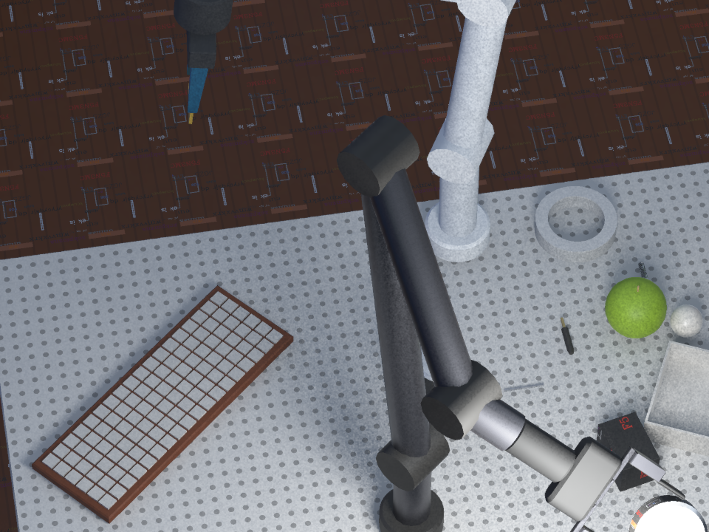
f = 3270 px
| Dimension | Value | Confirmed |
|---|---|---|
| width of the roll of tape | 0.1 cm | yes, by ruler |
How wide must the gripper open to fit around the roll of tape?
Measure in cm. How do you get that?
0.1 cm can't be right, so I'll go by the picture.
Depth ≈ 434.3 cm
Edge pixels: (535, 224), (616, 224)
Apparent span = 616 − 535 = 81 px
Actual span = depth × apparent span ÷ focal length = 434.3 × 81 ÷ 3270 = 10.8 cm
